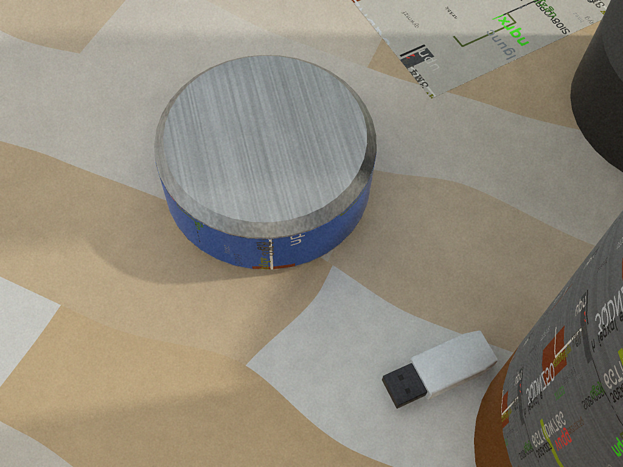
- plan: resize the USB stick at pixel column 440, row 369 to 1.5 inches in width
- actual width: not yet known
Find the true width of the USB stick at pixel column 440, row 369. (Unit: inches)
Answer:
0.6
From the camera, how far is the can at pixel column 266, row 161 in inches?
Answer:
11
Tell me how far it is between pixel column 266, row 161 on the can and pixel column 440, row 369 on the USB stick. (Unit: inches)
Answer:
3.9
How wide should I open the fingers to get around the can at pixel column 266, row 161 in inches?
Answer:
3.3
